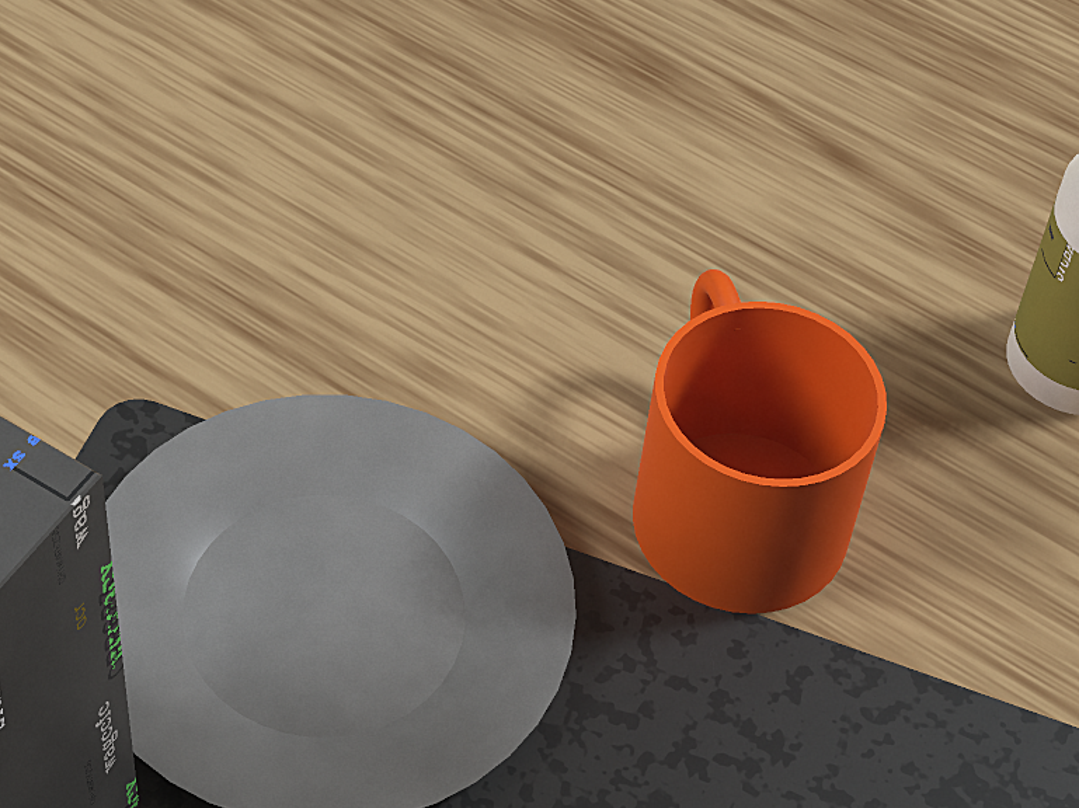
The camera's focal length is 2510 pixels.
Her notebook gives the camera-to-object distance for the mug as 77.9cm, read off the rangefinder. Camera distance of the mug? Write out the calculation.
Distance from the camera = 77.9 cm, as given
There's nothing to calculate: the depth is 77.9 cm.
